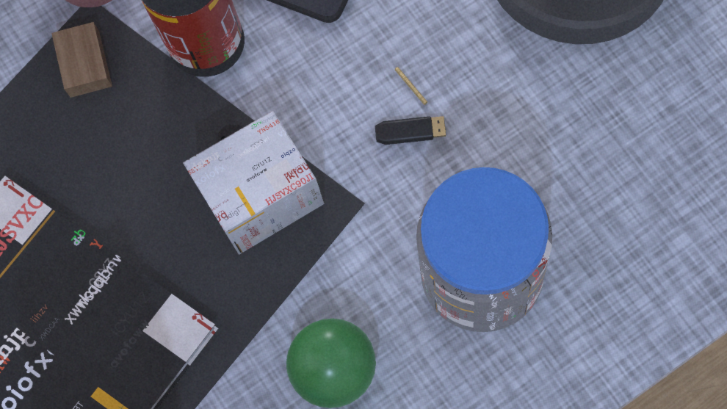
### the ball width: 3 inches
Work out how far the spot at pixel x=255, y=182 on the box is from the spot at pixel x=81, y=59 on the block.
9.2 inches

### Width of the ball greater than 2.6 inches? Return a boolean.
true

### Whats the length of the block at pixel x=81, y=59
2.6 inches

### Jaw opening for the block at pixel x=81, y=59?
1.7 inches

